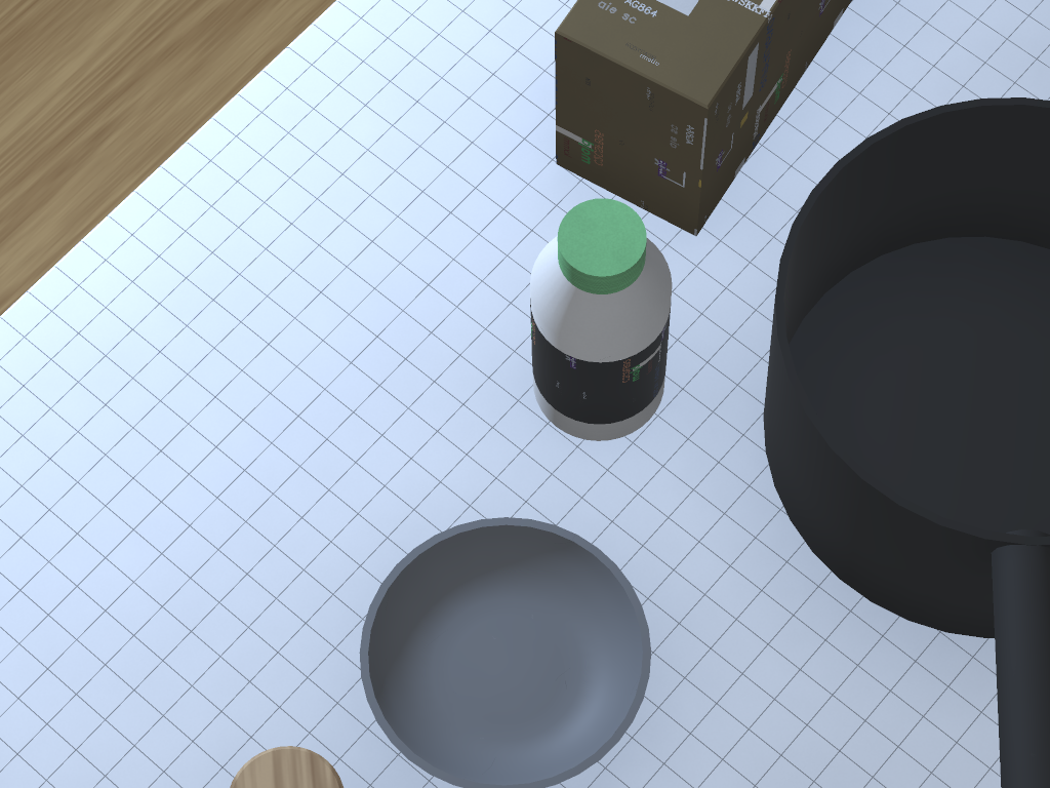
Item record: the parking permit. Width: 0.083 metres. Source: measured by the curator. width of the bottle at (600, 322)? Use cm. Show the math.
Depth ≈ 88.1 cm
Edges: (531, 319), (669, 319)
Apparent span = 669 - 531 = 138 px
Focal length ≈ 2530 px
Physical span = depth * apparent span / focal length = 88.1 * 138 / 2530 = 4.8 cm
